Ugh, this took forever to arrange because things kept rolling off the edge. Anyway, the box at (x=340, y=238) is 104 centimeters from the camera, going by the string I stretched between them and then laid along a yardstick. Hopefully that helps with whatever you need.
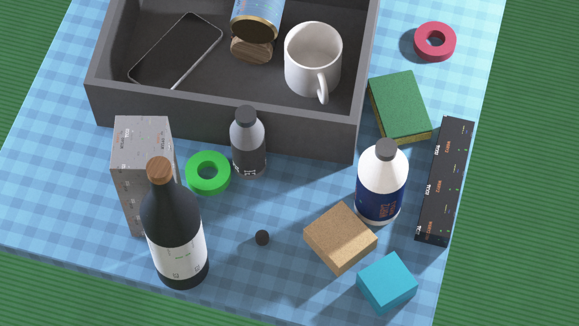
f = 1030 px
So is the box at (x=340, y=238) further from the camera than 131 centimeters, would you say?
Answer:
nope
